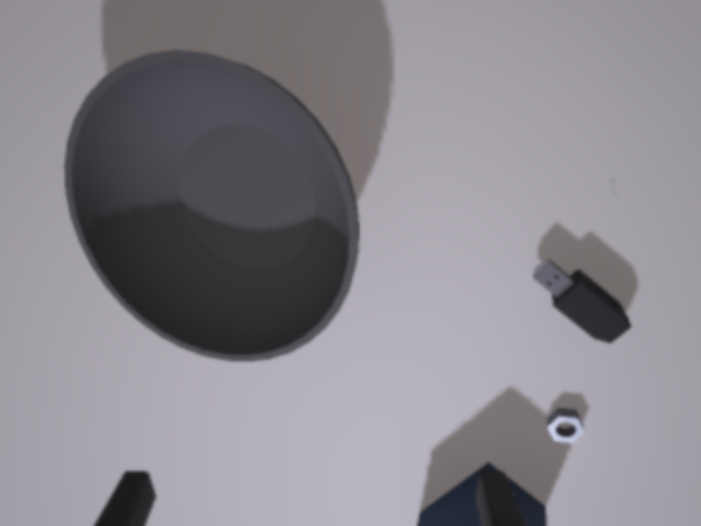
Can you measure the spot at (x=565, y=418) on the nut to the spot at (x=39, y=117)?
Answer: 25.1 cm
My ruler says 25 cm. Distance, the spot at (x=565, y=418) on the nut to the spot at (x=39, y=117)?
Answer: 25 cm
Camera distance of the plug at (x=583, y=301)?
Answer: 19.4 cm
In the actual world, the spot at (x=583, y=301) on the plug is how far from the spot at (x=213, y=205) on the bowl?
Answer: 14.7 cm
